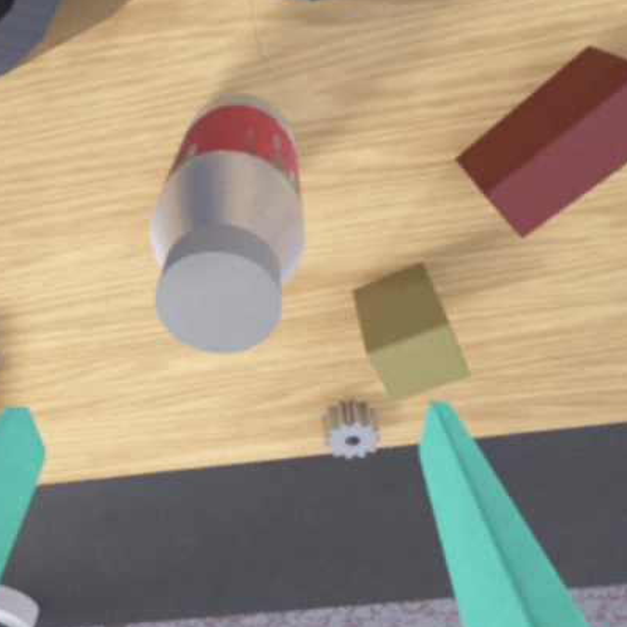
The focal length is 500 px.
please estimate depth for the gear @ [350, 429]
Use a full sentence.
Along the camera's viewing axis, the gear @ [350, 429] is 0.28 m out.

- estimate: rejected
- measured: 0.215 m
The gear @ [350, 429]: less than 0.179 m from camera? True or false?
False

